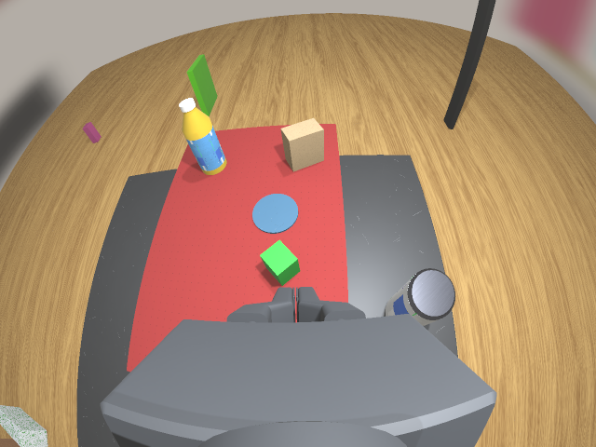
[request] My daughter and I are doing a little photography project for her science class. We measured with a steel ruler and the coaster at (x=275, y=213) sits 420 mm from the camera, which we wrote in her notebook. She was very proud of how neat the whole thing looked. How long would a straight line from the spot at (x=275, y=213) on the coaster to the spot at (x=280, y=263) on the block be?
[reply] 114 mm
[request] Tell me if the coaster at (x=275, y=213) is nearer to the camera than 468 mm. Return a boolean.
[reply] true
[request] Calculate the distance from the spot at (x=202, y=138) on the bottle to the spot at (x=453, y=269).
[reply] 1006 mm
